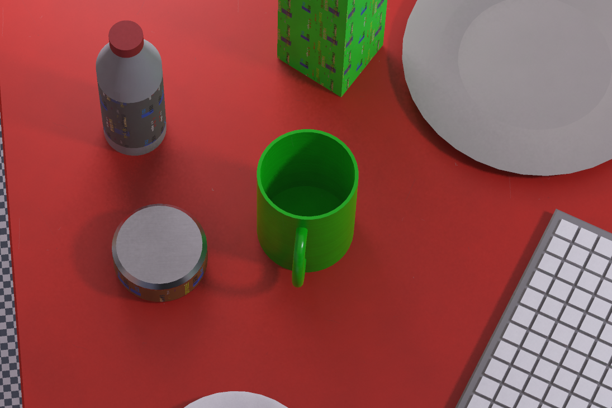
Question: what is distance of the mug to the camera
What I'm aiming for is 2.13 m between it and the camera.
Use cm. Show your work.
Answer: Real size ≈ 8.6 cm
Edges: (256, 208), (355, 208)
Size in pixels = 355 - 256 = 99 px
Focal length ≈ 2320 px
Distance = focal length × real size / size in pixels = 2320 × 8.6 / 99 = 201.5 cm
